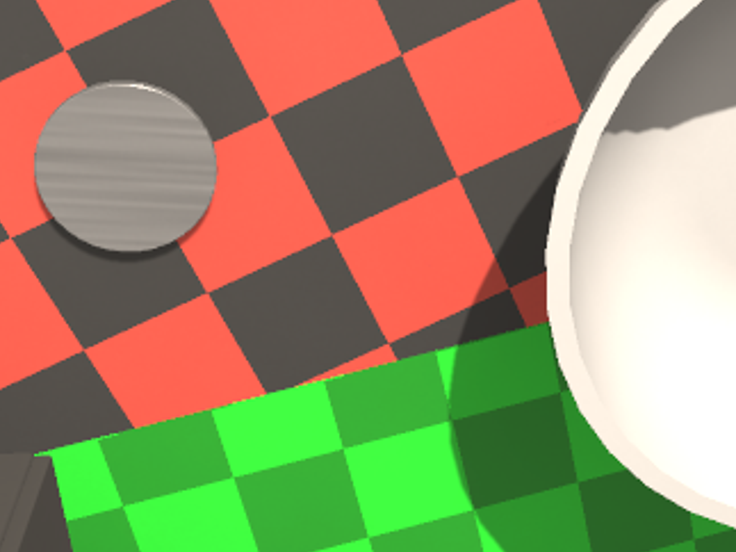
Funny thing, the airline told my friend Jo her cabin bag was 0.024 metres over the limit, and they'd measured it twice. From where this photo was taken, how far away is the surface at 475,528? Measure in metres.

0.208

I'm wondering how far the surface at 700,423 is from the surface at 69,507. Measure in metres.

0.099

